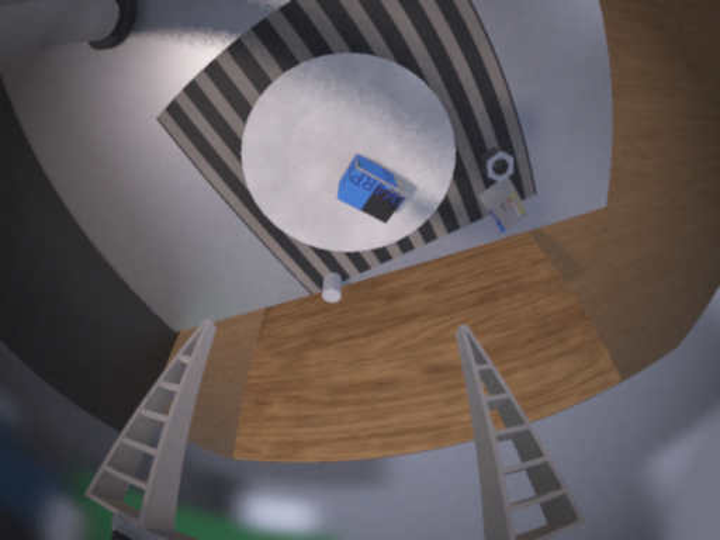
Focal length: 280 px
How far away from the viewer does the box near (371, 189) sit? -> Around 30.6 centimeters.
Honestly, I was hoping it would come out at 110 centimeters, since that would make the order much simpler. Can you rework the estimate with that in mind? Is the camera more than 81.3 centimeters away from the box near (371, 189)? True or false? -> false
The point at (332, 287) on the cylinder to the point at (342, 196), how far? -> Just about 16.3 centimeters.
